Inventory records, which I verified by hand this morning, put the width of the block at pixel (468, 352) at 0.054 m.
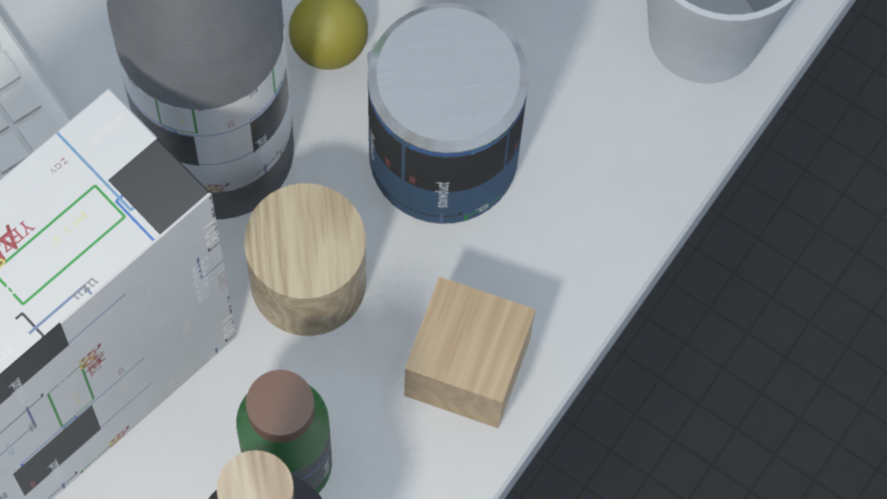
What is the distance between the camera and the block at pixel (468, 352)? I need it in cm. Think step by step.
Physical size ≈ 5.4 cm (given)
Endpoints: (418, 334), (519, 369)
Size in the image = √((519 - 418)² + (369 - 334)²) = 107 px
Focal length ≈ 2770 px
Depth = focal length × physical size / size in the image = 2770 × 5.4 / 107 = 139.8 cm
